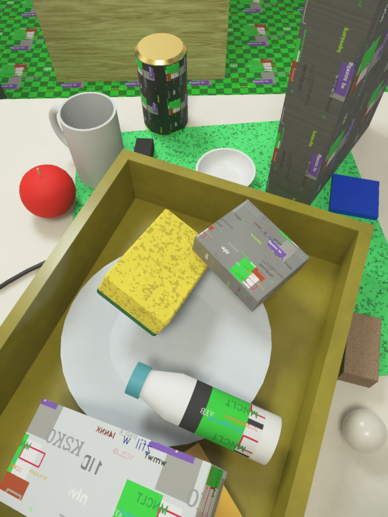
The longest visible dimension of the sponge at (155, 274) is 12 cm.
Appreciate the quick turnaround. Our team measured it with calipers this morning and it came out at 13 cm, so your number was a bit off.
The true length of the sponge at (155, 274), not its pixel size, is 13 cm.
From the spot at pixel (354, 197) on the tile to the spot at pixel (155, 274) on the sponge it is 34 cm.
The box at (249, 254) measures 10 cm across.
